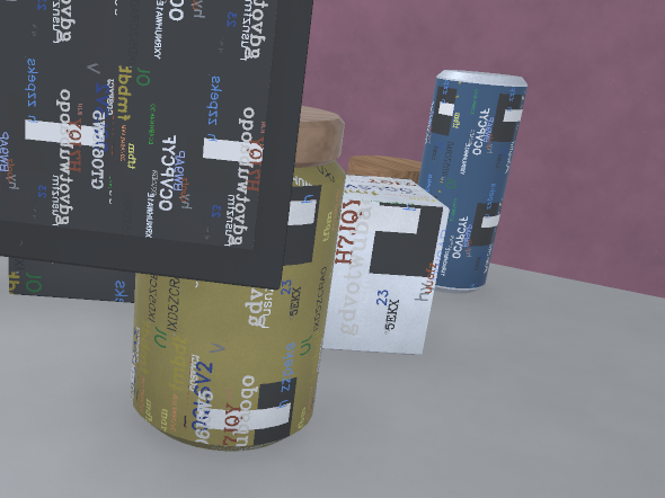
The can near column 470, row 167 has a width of 5.2 centimetres.
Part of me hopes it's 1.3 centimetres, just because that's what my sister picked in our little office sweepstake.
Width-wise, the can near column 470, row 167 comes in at 5.2 centimetres.
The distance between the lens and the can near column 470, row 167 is 43.2 centimetres.
